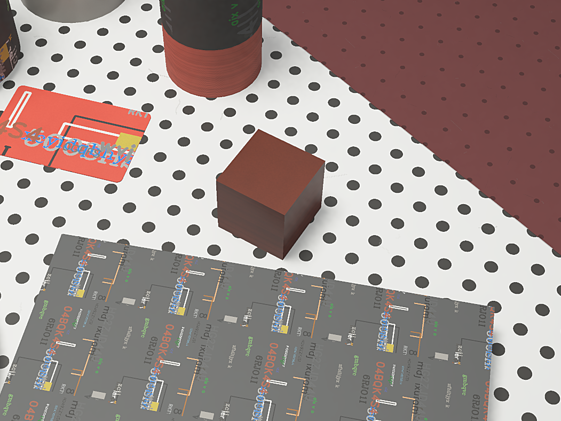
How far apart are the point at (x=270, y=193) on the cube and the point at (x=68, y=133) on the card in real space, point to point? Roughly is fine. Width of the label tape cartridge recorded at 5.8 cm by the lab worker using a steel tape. 14 cm
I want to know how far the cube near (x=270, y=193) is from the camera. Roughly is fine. 51 cm
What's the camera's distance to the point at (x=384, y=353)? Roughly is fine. 48 cm
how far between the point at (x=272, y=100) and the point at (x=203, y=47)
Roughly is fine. 6 cm
